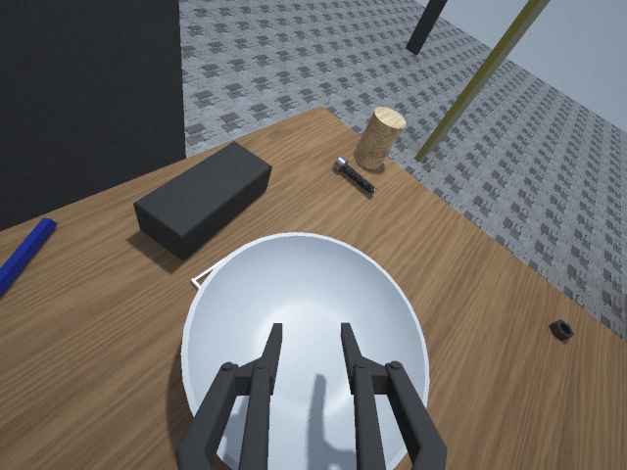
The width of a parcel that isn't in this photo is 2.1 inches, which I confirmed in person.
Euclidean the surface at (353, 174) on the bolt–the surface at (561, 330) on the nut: 10 inches
